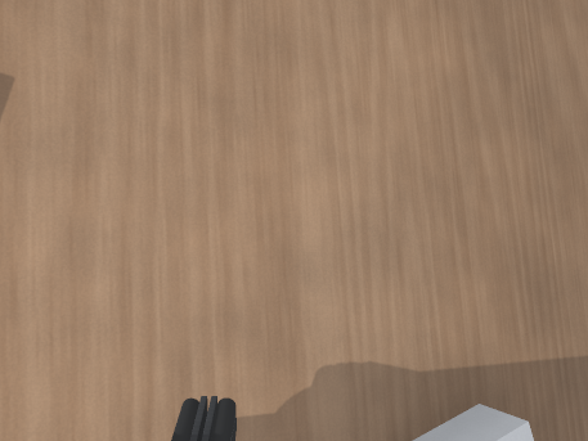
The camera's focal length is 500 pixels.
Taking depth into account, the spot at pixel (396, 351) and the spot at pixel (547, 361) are 8 cm apart.
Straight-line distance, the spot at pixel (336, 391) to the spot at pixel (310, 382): 1.1 cm.
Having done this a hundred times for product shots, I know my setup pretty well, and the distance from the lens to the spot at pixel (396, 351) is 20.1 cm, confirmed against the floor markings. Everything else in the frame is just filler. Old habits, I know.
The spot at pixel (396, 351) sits 20.1 cm from the camera.
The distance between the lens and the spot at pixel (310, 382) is 18.5 cm.
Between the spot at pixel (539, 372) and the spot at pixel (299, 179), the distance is 14 cm.
